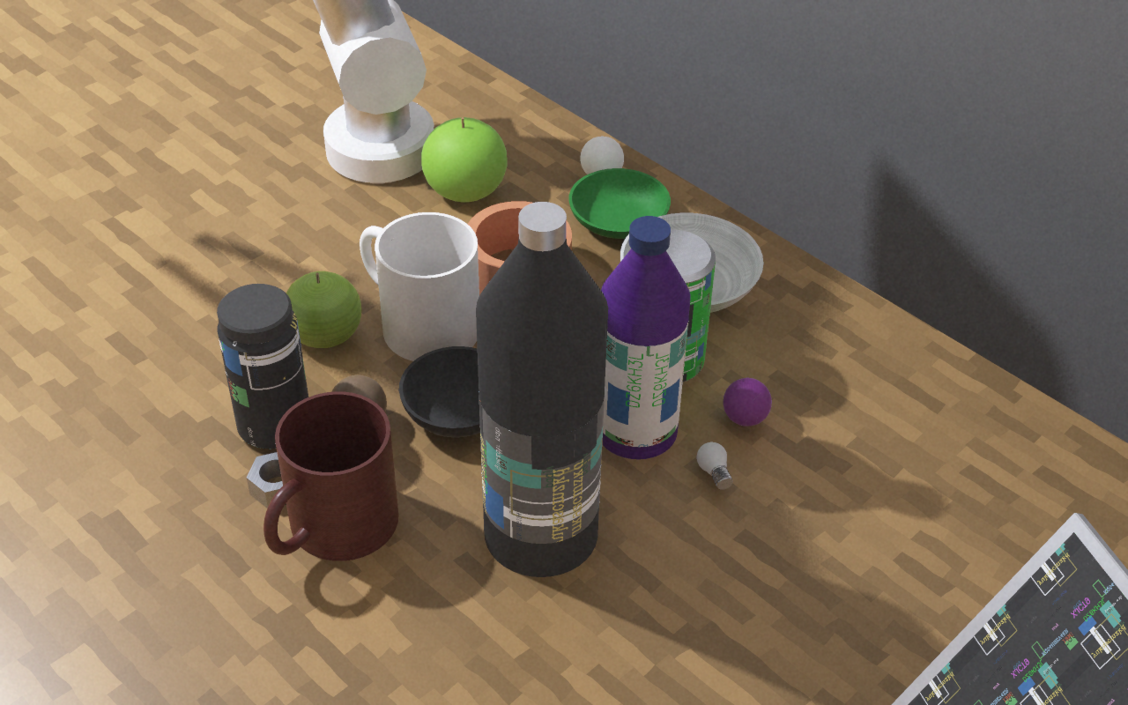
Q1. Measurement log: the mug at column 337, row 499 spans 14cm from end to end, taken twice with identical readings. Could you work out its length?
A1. 14cm.

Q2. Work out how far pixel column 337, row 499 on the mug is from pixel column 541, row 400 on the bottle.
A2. Straight line: 21.1cm.

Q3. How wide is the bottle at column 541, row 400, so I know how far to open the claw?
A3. 9.4cm

